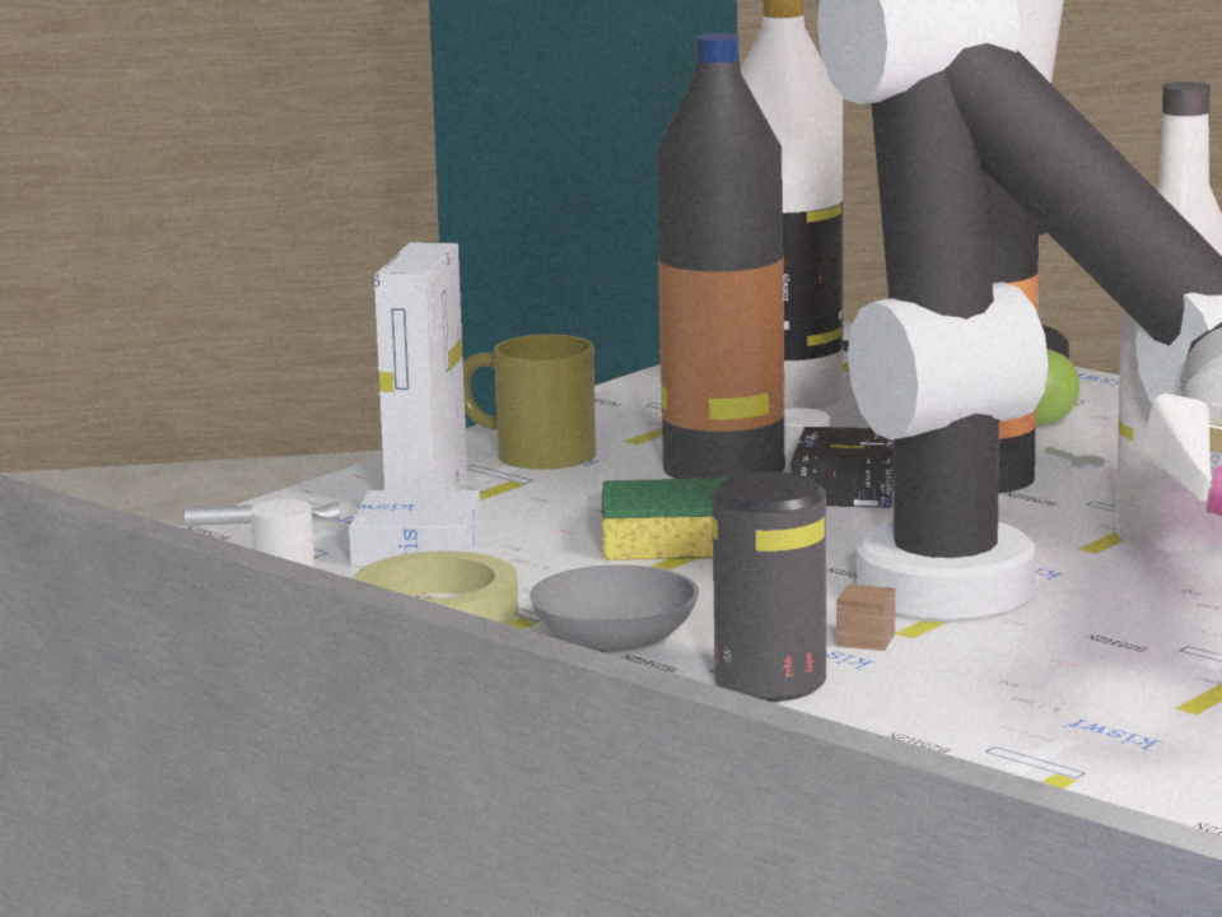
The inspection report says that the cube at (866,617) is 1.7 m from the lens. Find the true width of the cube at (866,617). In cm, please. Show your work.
Depth ≈ 170.0 cm (given)
Endpoints: (836, 617), (894, 617)
Apparent size = 894 - 836 = 58 px
Focal length ≈ 3170 px
Physical size = depth × apparent size / focal length = 170.0 × 58 / 3170 = 3.1 cm
